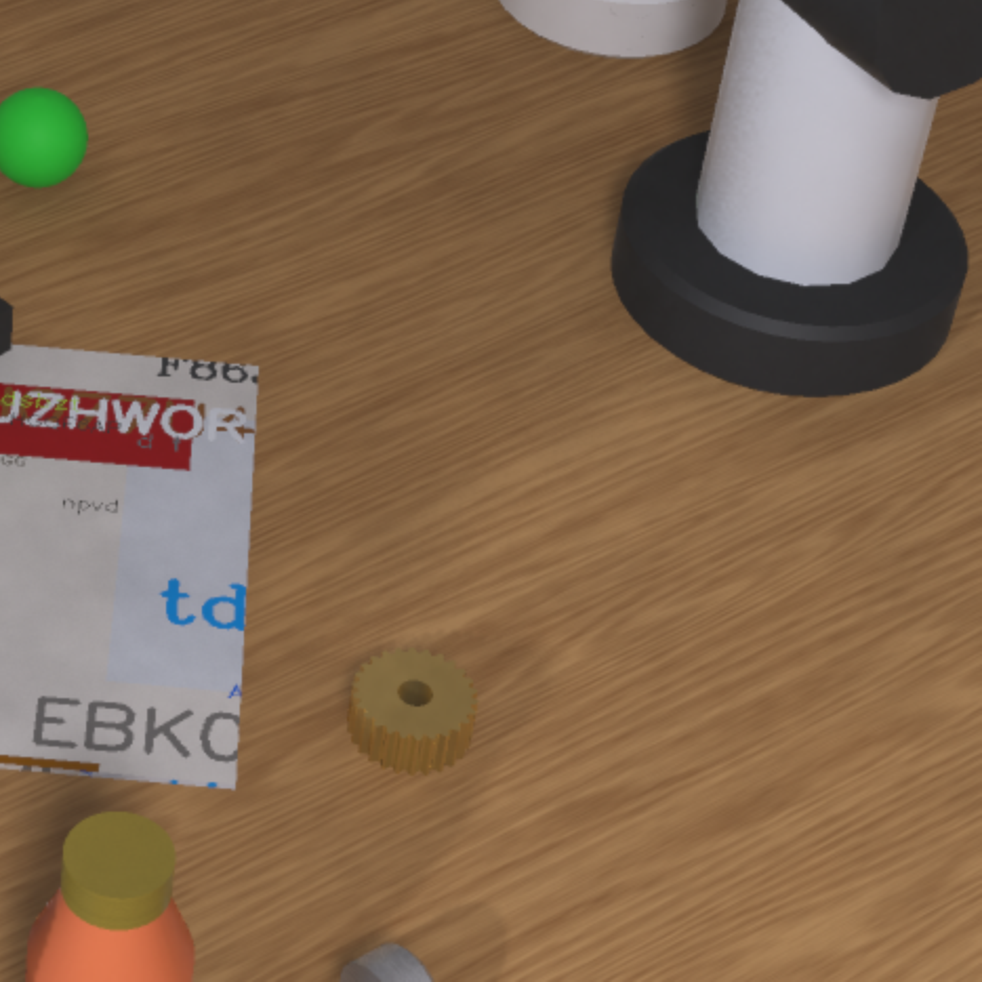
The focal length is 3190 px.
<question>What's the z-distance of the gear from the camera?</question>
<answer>approximately 104.3 cm</answer>
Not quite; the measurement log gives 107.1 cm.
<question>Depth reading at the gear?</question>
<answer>107.1 cm</answer>
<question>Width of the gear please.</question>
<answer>approximately 4.2 cm</answer>
